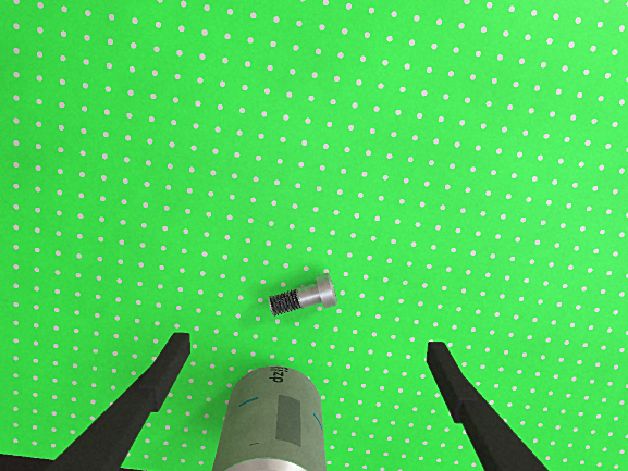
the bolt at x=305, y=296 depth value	33 cm.
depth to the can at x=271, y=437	28 cm.
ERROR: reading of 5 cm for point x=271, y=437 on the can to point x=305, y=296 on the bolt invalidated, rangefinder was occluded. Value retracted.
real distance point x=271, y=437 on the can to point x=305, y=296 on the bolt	10 cm.
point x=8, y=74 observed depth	31 cm.
